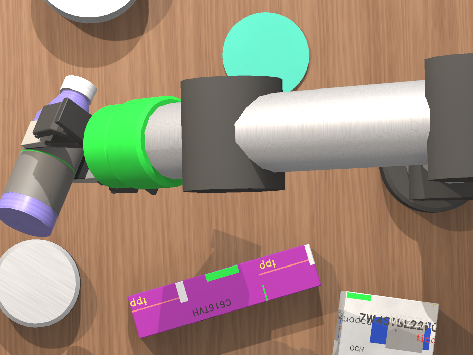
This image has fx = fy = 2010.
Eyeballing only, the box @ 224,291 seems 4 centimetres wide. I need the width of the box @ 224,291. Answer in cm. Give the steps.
Depth: about 193.9 cm
Opposite edges: (218, 270), (230, 311)
Apparent size = sqrt((230 - 218)^2 + (311 - 270)^2) = 43 px
Physical size = depth * apparent size / focal length = 193.9 * 43 / 2010 = 4.1 cm
